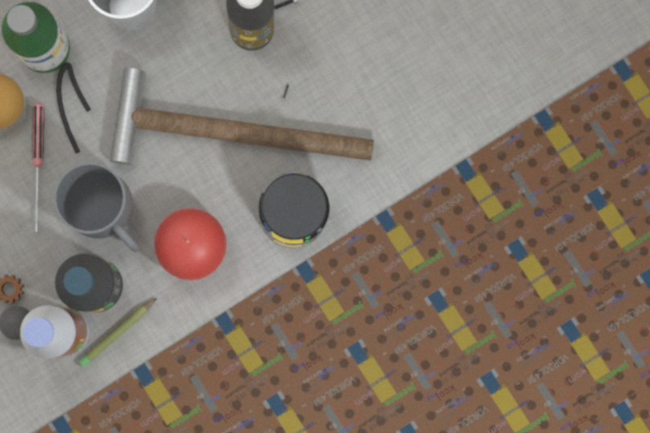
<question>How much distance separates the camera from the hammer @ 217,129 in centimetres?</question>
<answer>About 145 centimeters</answer>
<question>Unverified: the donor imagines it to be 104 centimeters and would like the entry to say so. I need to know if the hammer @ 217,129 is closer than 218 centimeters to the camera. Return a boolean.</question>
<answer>True</answer>
